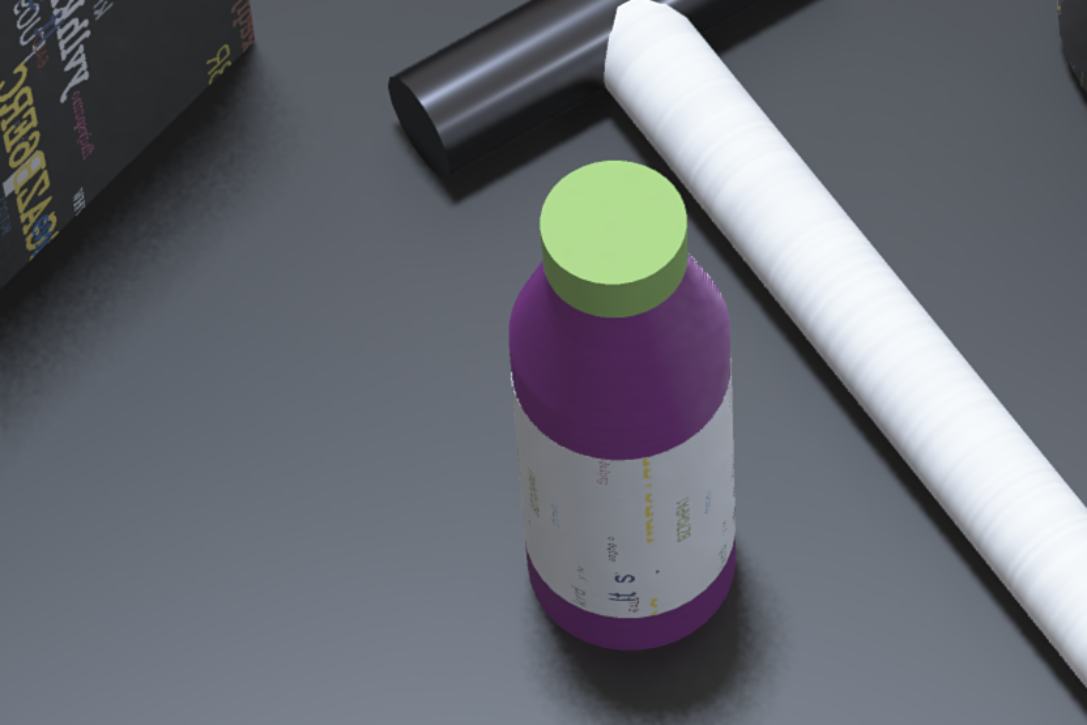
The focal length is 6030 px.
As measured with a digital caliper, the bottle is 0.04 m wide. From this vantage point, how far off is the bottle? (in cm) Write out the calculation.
Physical size = 4.0 cm (your figure)
Edges: (514, 409), (732, 401)
Size in pixels = √((732 − 514)² + (409 − 401)²) = 218 px
Depth = focal length × physical size / size in pixels = 6030 × 4.0 / 218 = 110.6 cm
